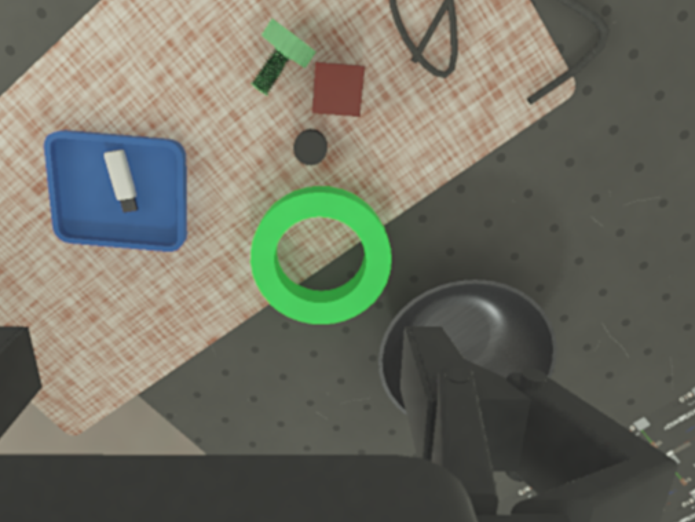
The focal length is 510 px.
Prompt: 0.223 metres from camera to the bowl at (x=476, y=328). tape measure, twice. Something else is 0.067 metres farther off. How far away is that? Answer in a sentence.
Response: That comes to 0.29 metres.

